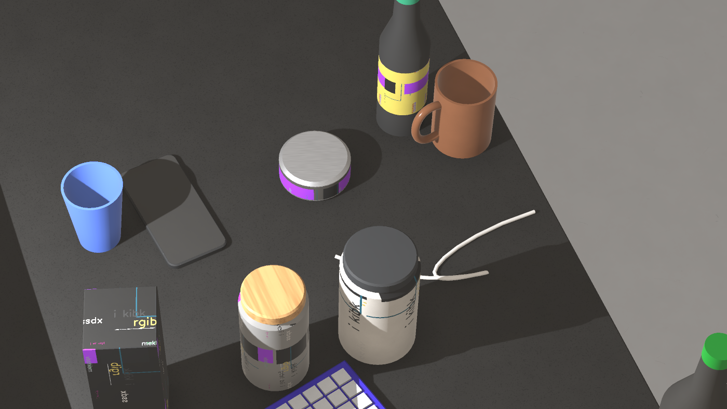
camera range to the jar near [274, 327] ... 1.9 metres.
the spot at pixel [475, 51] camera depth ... 3.3 metres.
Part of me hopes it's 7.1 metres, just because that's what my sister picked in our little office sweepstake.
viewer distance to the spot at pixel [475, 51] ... 3.3 metres.
